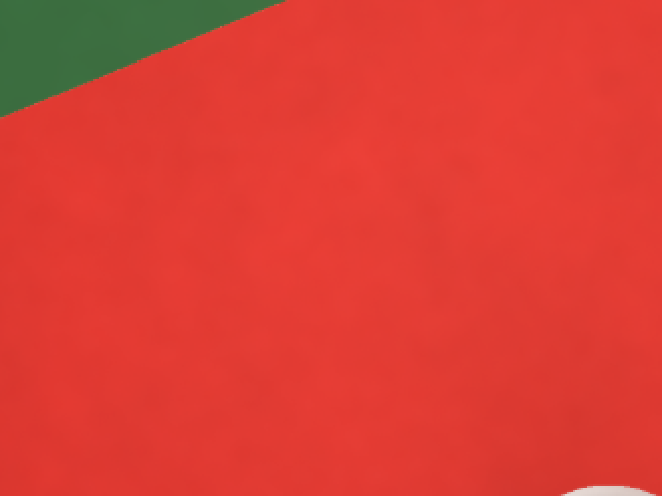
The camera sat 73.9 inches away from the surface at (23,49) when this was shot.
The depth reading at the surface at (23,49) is 73.9 inches.
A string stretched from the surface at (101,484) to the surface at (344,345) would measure 5.2 inches.
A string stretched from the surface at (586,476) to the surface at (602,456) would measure 0.4 inches.
